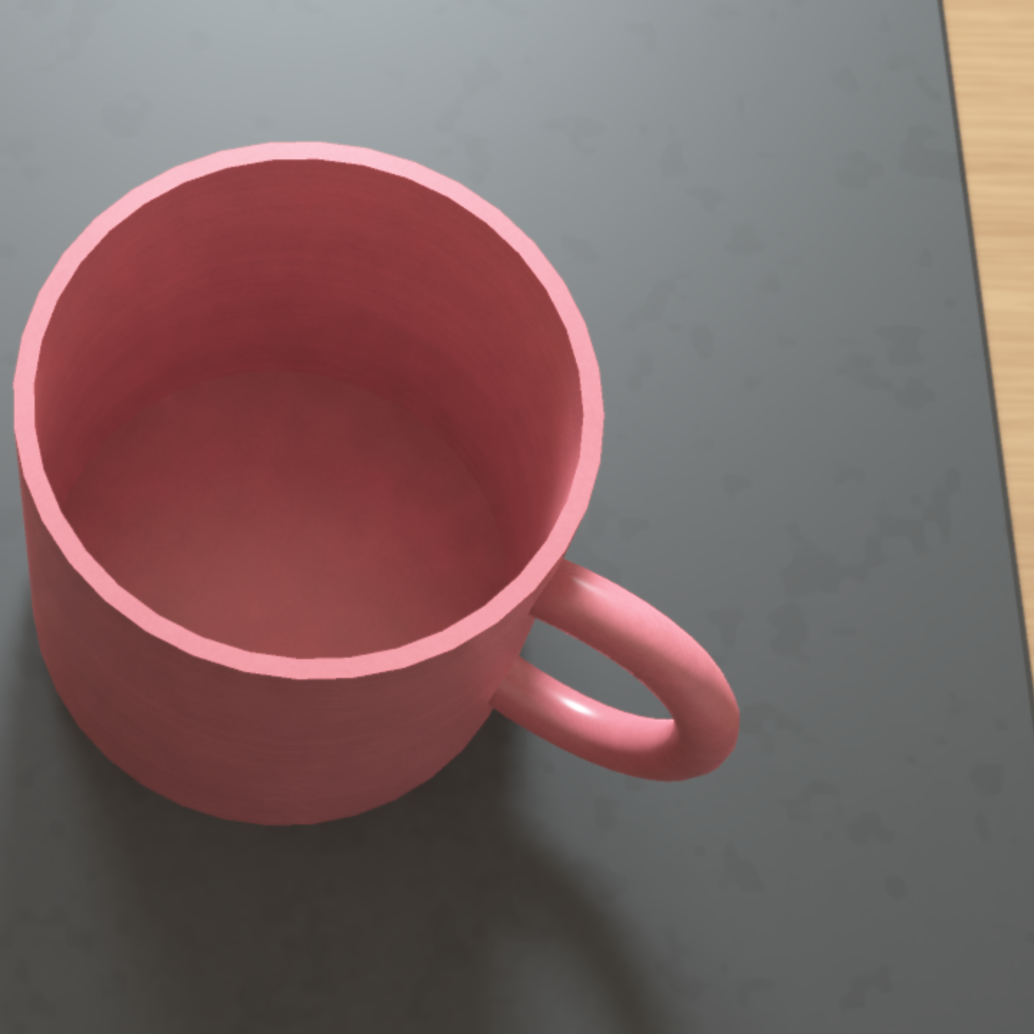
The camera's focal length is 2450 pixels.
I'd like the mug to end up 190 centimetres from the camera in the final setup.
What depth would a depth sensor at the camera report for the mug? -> 44.4 centimetres
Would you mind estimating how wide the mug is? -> 8.6 centimetres
